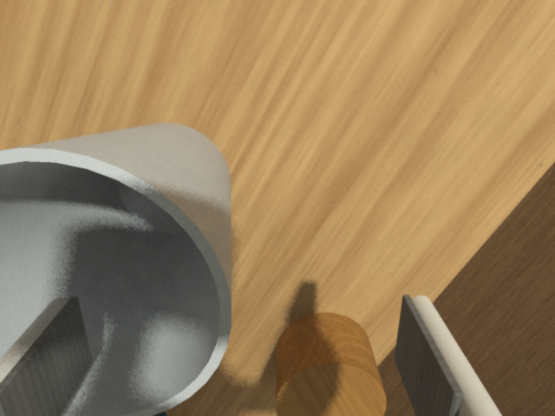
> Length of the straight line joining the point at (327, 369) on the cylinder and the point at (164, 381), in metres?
Just about 0.094 metres.
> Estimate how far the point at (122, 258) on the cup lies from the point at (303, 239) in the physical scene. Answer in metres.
The distance is about 0.089 metres.
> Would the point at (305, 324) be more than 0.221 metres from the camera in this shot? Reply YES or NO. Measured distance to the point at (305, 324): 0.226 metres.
YES.
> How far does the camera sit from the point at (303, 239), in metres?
0.214 metres.
